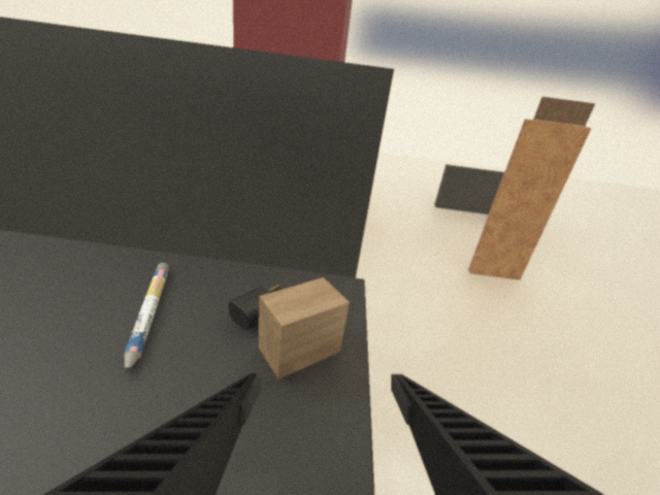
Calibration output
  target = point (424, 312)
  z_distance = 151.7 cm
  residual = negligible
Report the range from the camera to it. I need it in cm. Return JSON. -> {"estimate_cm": 151.7}
